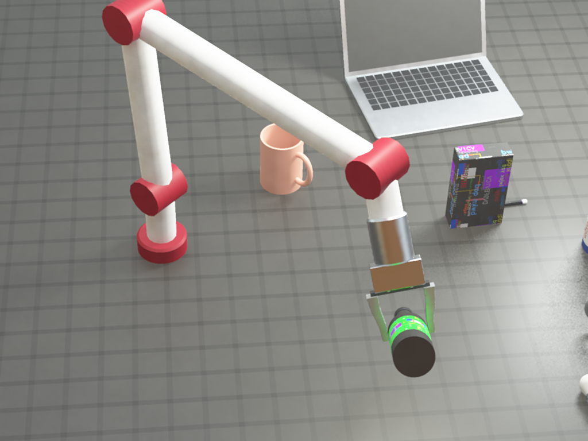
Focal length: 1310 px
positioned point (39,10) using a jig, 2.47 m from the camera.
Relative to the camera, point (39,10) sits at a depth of 2.47 m.
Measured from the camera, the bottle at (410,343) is 1.61 m away.
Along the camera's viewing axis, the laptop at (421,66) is 2.34 m out.
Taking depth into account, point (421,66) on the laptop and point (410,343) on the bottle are 0.85 m apart.
